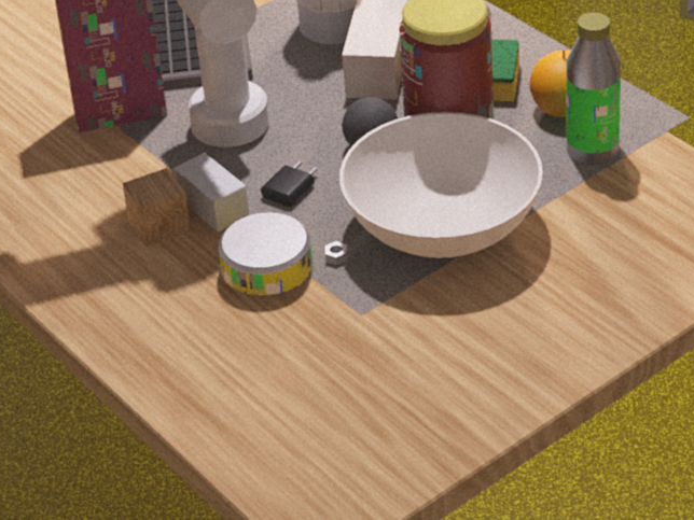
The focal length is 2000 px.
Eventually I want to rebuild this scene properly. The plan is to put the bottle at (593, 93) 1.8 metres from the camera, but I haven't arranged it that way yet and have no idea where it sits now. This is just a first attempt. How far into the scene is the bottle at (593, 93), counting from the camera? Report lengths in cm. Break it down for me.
Physical size ≈ 5.1 cm
Edge pixels: (566, 88), (620, 88)
Size in the image = 620 − 566 = 54 px
Depth = focal length × physical size ÷ size in the image = 2000 × 5.1 ÷ 54 = 188.9 cm
